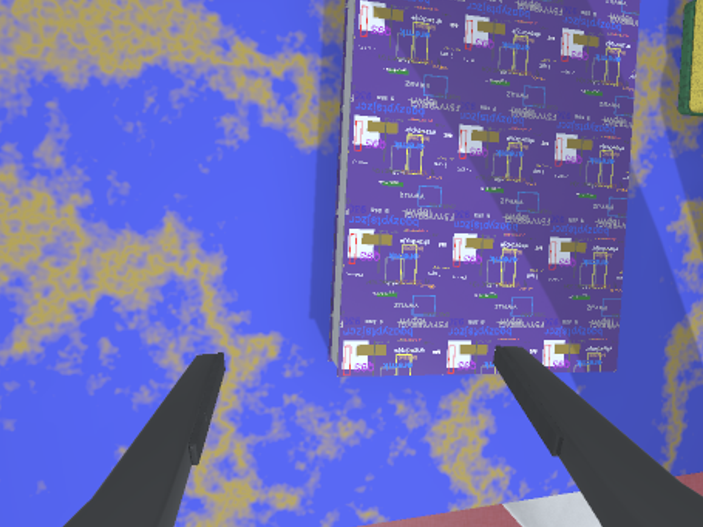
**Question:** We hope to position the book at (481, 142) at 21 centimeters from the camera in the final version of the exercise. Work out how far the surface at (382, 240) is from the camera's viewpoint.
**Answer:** About 21.1 centimeters

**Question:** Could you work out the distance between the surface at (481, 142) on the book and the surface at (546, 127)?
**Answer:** About 3.9 centimeters

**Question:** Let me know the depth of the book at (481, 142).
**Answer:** About 21.9 centimeters

